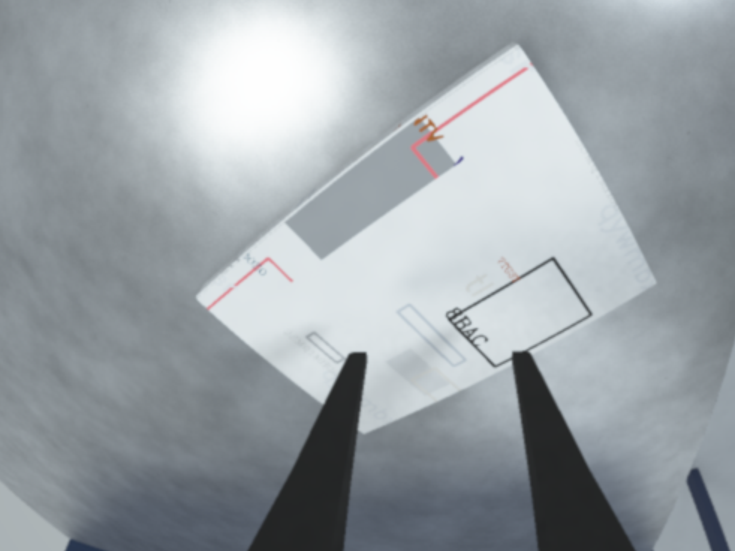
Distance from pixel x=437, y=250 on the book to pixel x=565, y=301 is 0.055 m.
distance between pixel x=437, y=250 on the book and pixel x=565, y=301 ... 0.055 m
